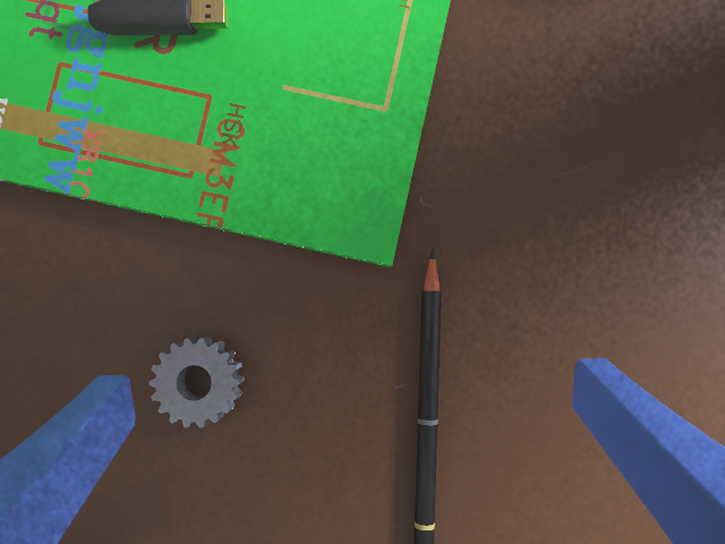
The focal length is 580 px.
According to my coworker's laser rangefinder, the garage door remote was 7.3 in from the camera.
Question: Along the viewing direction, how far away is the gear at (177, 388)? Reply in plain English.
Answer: The distance between the lens and the gear at (177, 388) is 8.1 in.

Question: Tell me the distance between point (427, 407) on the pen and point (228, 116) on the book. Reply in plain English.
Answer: The 3D distance between point (427, 407) on the pen and point (228, 116) on the book comes to 5 in.

